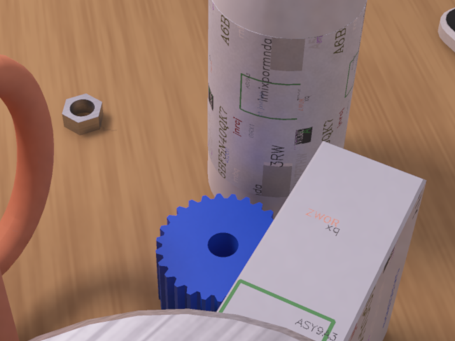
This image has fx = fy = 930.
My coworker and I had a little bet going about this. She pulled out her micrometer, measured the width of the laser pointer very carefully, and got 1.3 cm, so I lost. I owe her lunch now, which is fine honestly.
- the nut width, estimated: 1.4 cm
